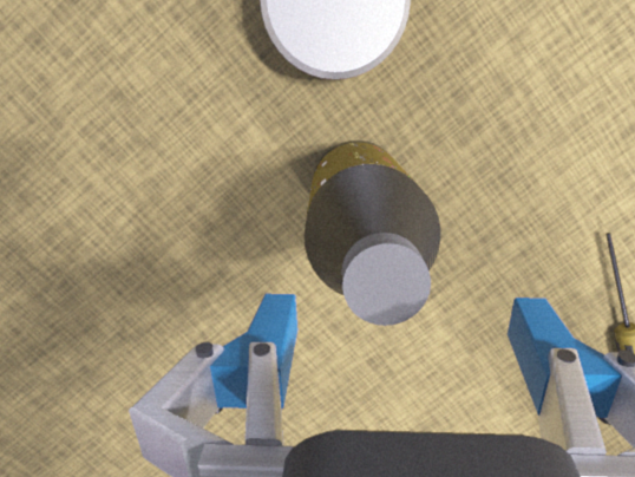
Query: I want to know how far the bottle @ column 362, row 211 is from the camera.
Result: 19.3 centimetres.
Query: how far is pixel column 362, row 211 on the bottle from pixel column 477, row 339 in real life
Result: 22.7 centimetres.
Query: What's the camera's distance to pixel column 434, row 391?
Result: 38.8 centimetres.
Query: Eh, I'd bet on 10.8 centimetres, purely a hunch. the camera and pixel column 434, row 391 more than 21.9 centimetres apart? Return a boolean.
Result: True
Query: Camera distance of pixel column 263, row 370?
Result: 12.3 centimetres.
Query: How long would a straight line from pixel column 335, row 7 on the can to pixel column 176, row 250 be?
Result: 19.5 centimetres.
